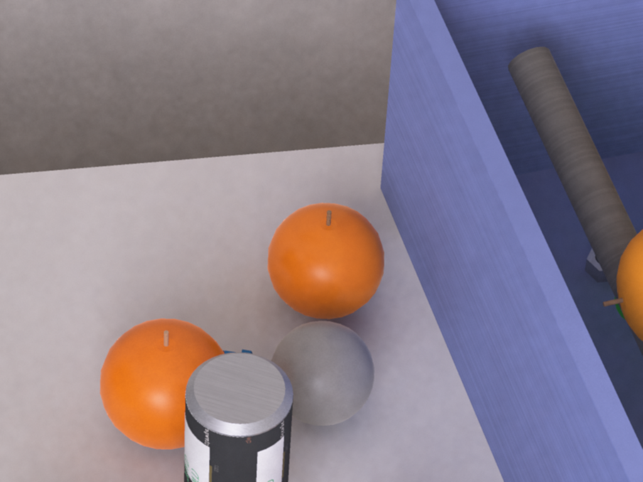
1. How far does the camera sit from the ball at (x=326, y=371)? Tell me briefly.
Relative to the camera, the ball at (x=326, y=371) sits at a depth of 1.56 m.
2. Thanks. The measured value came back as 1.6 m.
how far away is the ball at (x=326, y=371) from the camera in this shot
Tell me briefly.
The ball at (x=326, y=371) is at a depth of 1.6 m.
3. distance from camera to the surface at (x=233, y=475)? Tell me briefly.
Relative to the camera, the surface at (x=233, y=475) sits at a depth of 1.49 m.
